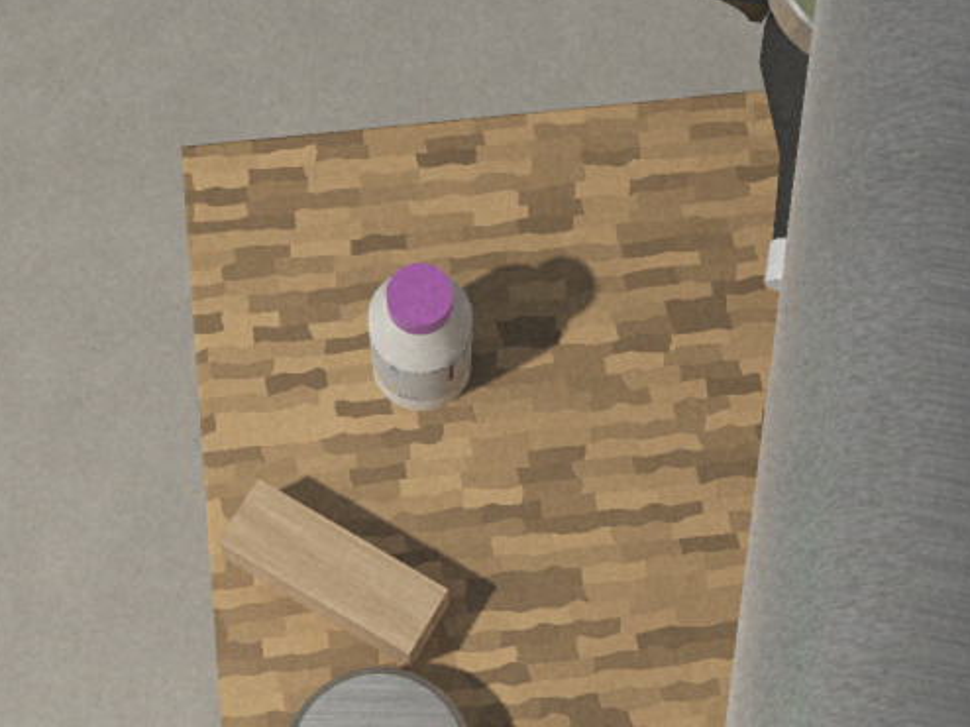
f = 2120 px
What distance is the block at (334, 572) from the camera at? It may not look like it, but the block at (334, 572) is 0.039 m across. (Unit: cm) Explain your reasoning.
True size = 3.9 cm (given)
Opposite edges: (311, 610), (354, 535)
Apparent size = √((354 - 311)² + (610 - 535)²) = 86 px
Distance = focal length · true size / apparent size = 2120 · 3.9 / 86 = 96.1 cm
